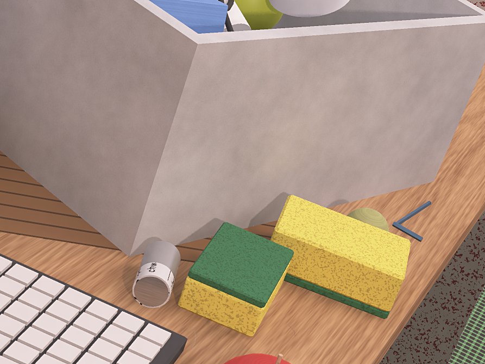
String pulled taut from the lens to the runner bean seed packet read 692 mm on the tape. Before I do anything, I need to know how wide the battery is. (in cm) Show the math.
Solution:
Depth ≈ 87.6 cm
Edge pixels: (138, 268), (174, 280)
Span in the image = √((174 - 138)² + (280 - 268)²) = 38 px
Focal length ≈ 1290 px
Real span = depth · span in the image / focal length = 87.6 · 38 / 1290 = 2.6 cm
